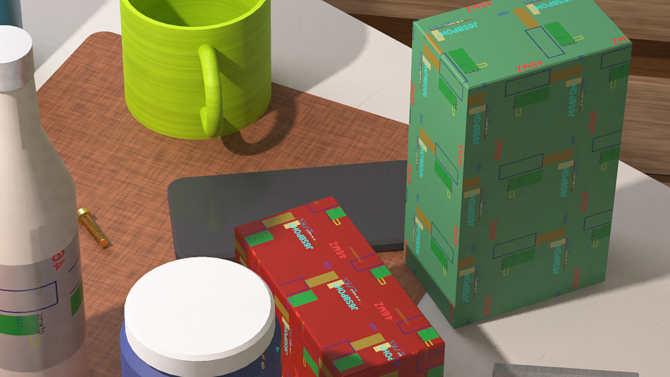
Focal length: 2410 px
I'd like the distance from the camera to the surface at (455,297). 1.32 m
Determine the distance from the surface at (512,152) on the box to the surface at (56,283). 0.25 m
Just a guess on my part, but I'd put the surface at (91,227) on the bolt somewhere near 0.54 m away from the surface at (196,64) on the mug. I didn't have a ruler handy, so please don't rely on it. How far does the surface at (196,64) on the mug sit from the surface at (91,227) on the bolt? 0.12 m
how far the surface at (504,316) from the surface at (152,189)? 0.23 m
